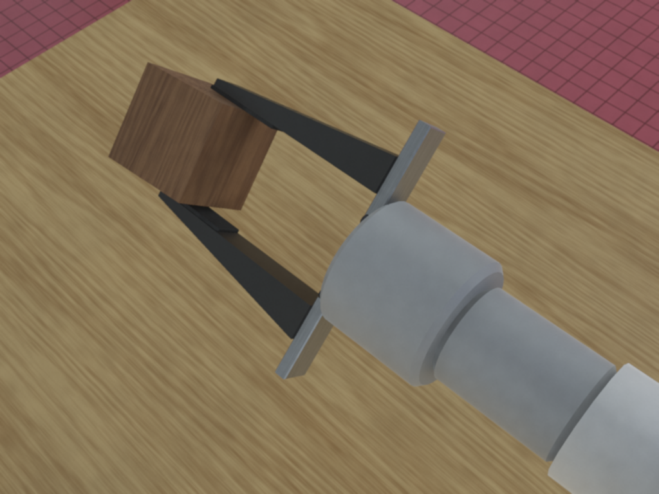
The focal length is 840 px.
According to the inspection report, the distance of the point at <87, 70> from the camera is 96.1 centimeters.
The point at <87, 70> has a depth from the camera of 96.1 centimeters.
